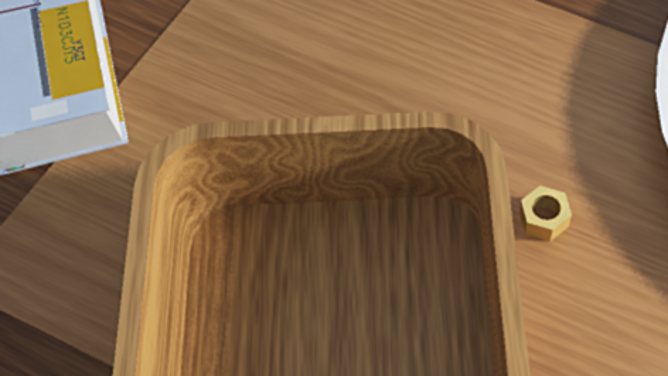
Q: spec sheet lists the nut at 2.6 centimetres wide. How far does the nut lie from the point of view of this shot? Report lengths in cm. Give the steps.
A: True size = 2.6 cm (your figure)
Edge pixels: (521, 206), (569, 220)
Size in the image = sqrt((569 - 521)^2 + (220 - 206)^2) = 50 px
Focal length: about 840 px
Distance = focal length * true size / size in the image = 840 * 2.6 / 50 = 43.7 cm
